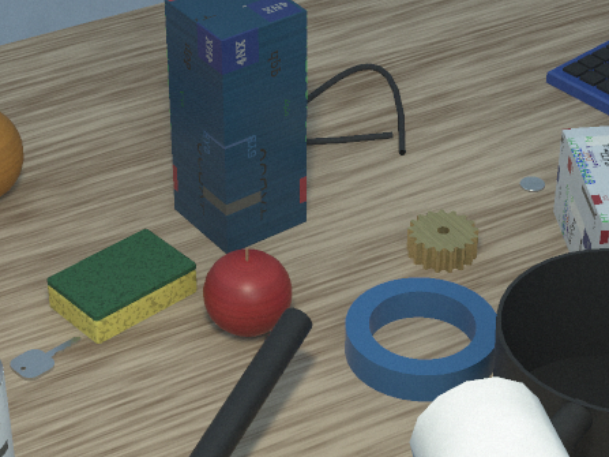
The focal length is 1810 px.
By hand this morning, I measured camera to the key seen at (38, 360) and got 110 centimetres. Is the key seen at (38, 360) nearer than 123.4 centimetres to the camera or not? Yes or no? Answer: Yes.
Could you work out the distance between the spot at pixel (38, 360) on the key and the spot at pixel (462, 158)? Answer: Approx. 35.5 centimetres.
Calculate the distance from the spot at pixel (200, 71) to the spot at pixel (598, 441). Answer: Approx. 35 centimetres.
